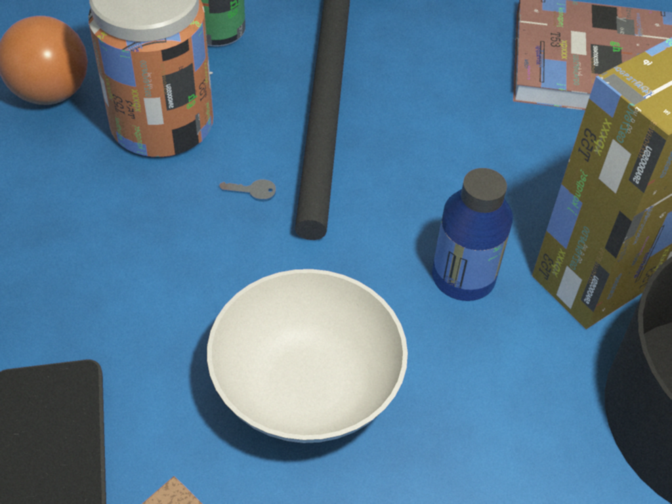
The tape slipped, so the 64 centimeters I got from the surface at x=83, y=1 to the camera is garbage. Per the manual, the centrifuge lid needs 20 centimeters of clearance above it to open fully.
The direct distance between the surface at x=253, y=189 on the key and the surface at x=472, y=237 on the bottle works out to 20 centimeters.
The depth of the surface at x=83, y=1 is 95 centimeters.
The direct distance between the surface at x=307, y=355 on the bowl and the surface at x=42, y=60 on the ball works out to 33 centimeters.
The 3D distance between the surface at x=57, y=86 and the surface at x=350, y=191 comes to 26 centimeters.
